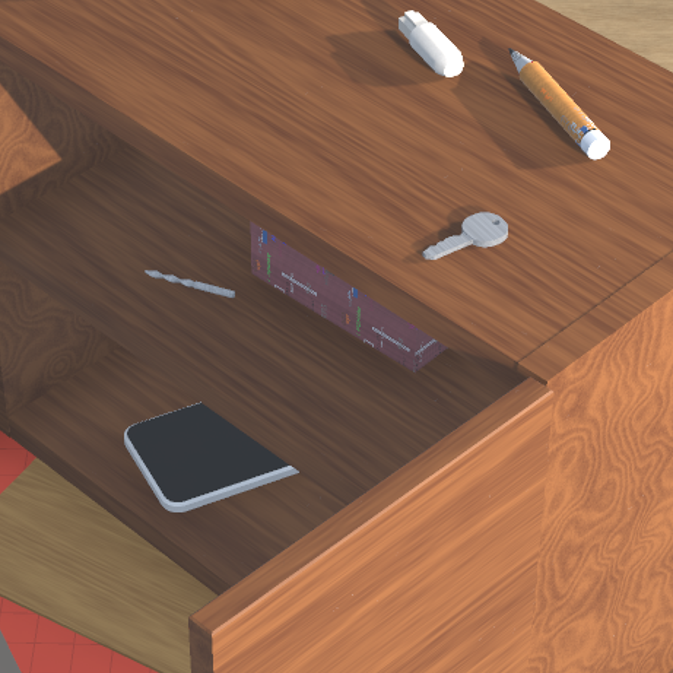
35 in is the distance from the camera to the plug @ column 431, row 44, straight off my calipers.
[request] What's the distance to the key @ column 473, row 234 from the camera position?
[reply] around 32 in
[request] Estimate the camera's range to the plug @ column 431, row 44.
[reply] 35 in
